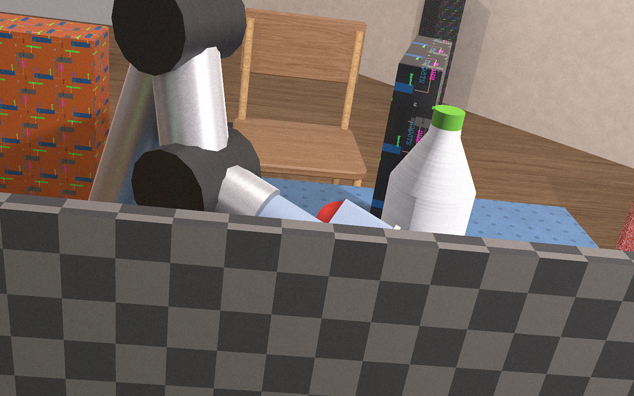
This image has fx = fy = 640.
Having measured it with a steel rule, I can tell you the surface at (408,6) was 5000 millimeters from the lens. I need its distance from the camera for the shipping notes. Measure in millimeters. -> 5000
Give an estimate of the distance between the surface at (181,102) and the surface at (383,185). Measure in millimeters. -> 393
